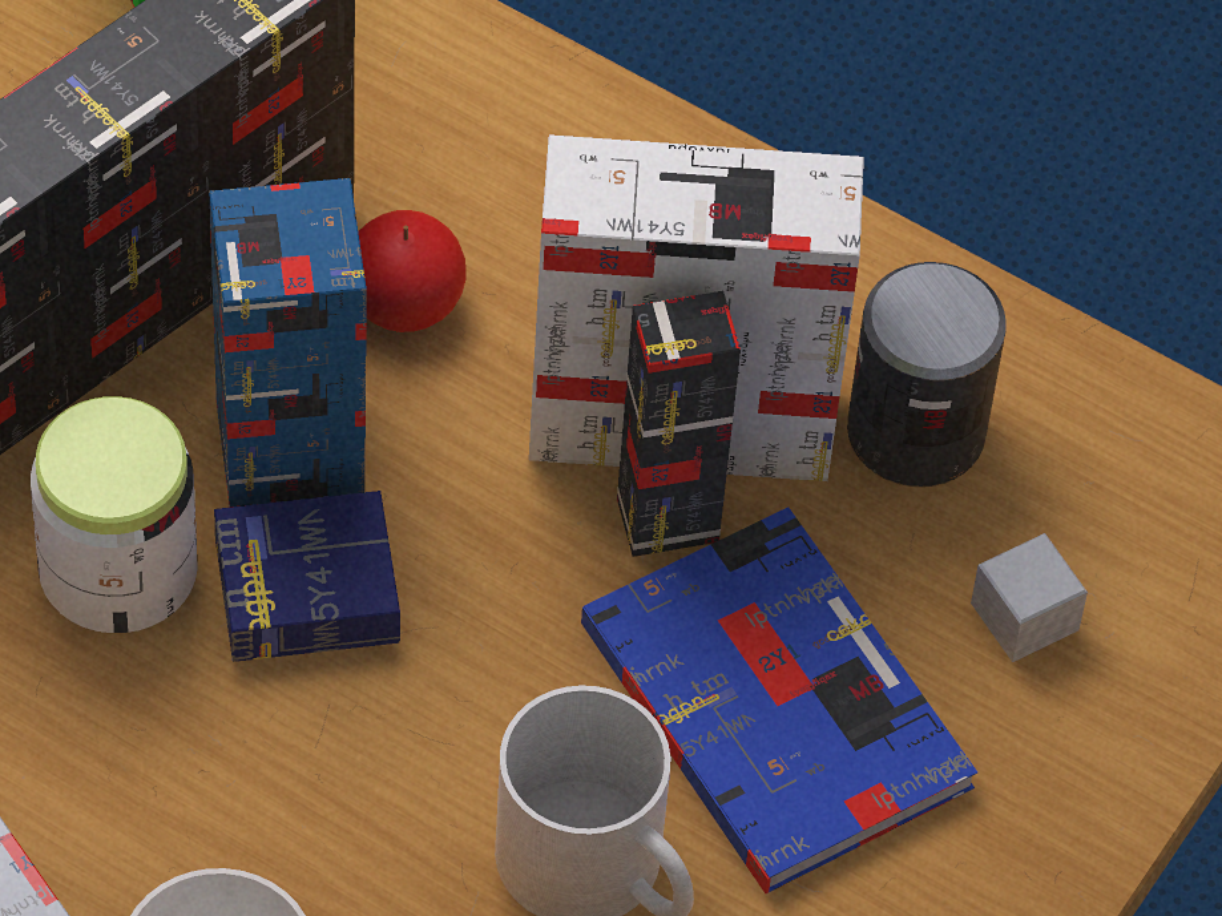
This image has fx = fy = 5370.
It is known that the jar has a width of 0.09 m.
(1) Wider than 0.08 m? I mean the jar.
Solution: yes
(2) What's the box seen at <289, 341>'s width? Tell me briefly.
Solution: 0.08 m wide.
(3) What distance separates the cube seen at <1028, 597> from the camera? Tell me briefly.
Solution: The depth is 3.05 m.
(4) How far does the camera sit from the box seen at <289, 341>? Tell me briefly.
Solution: The depth is 2.99 m.
